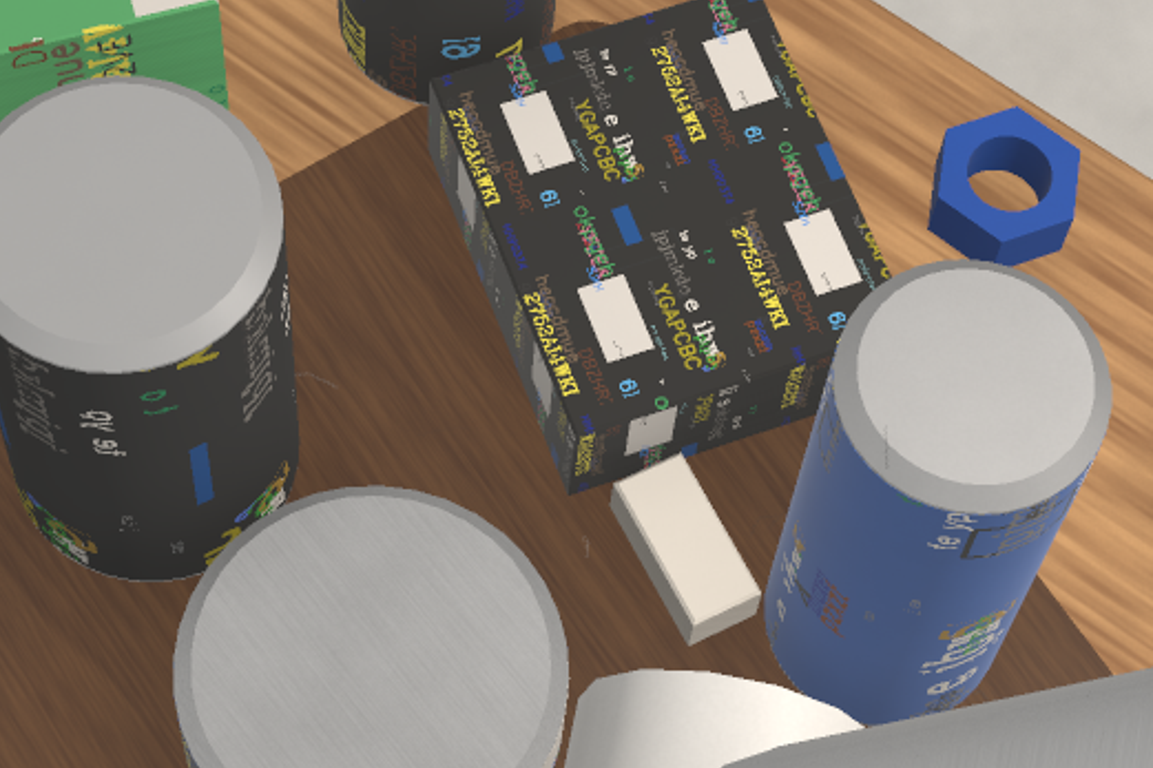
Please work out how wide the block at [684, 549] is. roughly 19 mm
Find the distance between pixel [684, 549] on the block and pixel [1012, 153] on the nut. roughly 134 mm
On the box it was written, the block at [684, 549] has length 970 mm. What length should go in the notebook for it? It looks closer to 39 mm, so I'd double-check that 970 mm.
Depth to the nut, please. roughly 766 mm
